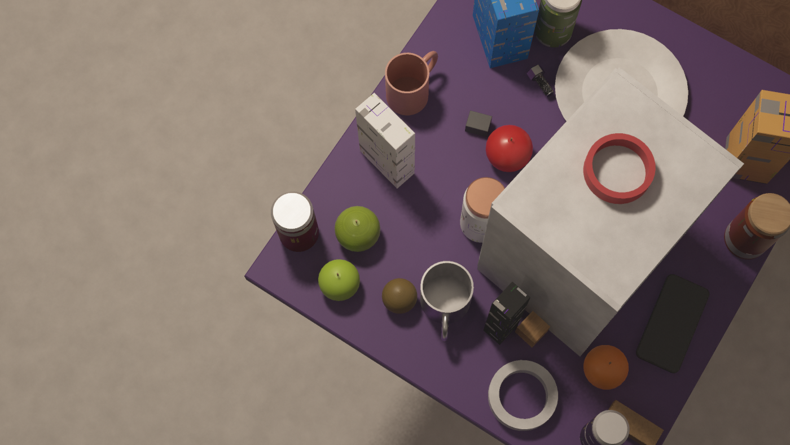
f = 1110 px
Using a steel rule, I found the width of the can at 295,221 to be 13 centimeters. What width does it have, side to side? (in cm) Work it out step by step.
Real span: about 13.0 cm (given)
So the width is 13.0 cm.
